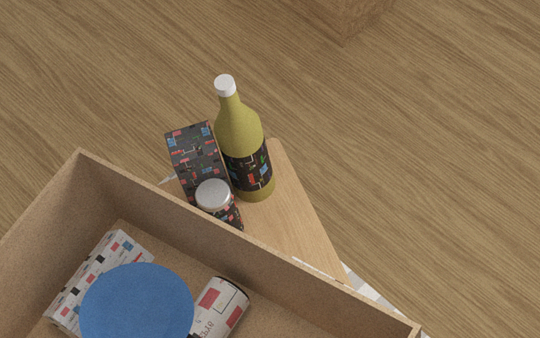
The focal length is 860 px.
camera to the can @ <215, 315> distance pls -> roughly 1.33 m
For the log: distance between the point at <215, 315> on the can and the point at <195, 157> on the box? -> roughly 0.25 m
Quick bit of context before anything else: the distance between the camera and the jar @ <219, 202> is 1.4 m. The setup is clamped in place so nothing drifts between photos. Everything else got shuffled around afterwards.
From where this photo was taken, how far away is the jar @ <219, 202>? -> 1.4 m
